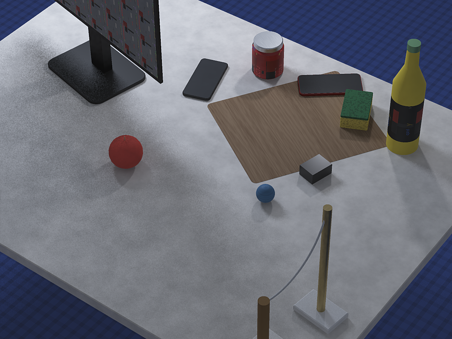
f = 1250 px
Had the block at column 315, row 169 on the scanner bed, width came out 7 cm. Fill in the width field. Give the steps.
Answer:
Actual span ~ 7.0 cm (as stated)
There's nothing to calculate: the width is 7.0 cm.
